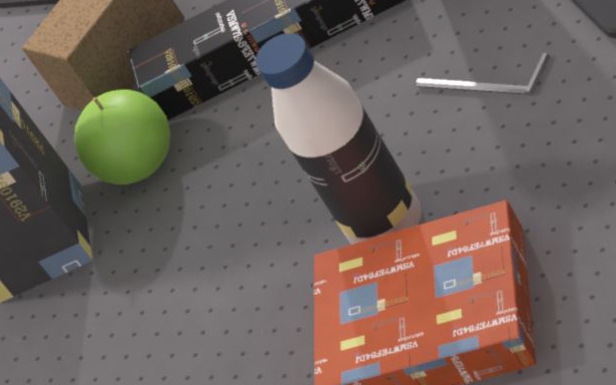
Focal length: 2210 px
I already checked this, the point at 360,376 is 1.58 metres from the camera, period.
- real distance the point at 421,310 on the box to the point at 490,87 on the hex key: 0.24 metres
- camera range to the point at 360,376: 1.58 metres
